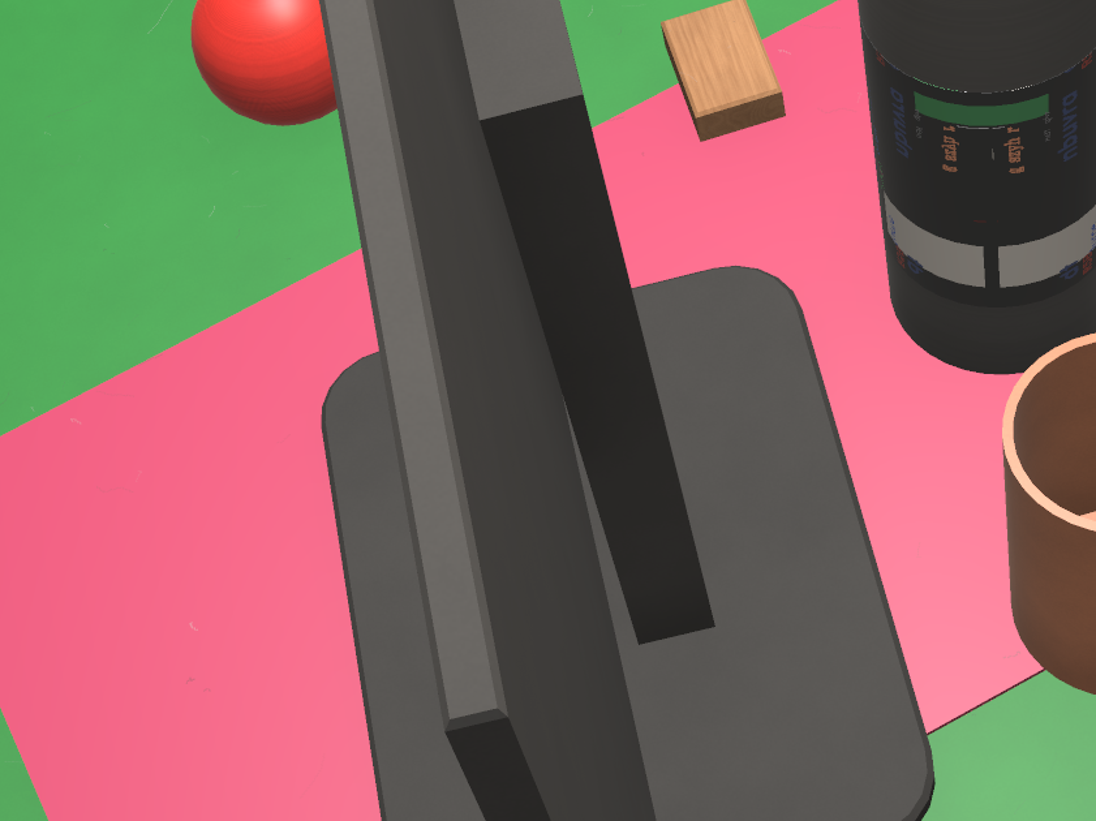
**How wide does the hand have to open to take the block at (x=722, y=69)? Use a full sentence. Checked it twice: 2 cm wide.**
The block at (x=722, y=69) measures 2 cm across.

